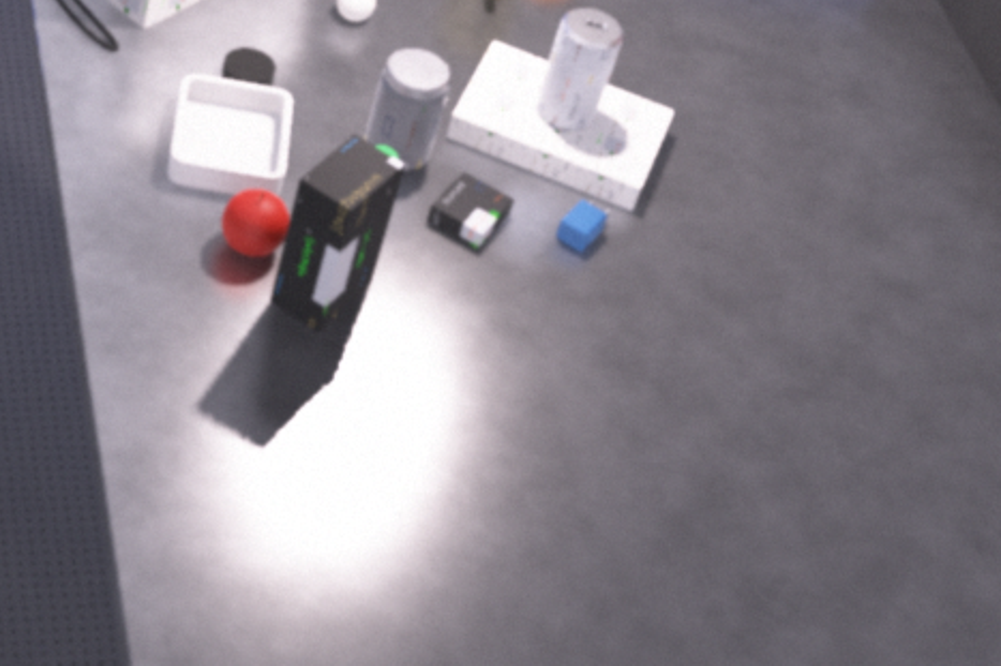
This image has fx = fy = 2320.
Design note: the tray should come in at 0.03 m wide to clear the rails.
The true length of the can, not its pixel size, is 0.13 m.
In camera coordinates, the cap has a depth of 2.49 m.
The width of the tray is 0.12 m.
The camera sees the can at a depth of 2.43 m.
